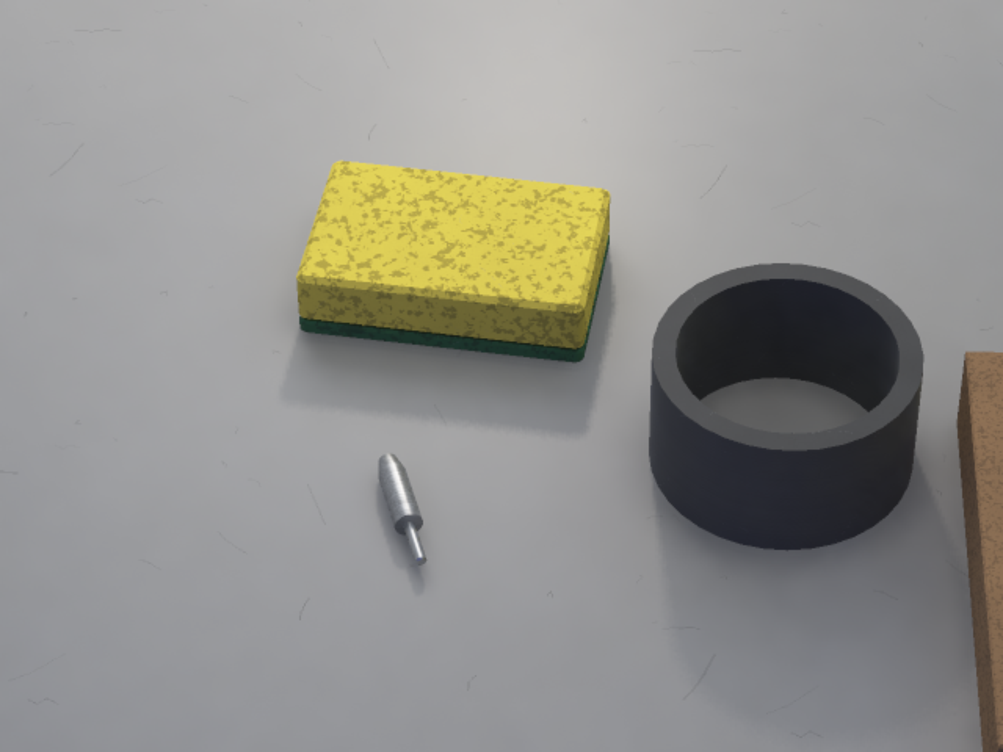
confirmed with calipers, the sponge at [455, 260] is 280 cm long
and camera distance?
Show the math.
280 cm can't be right, so I'll go by the picture.
Real size ≈ 10.6 cm
Opposite edges: (308, 244), (601, 276)
Apparent size = √((601 − 308)² + (276 − 244)²) = 295 px
Focal length ≈ 3350 px
Distance from the camera = focal length × real size ÷ apparent size = 3350 × 10.6 ÷ 295 = 120.4 cm
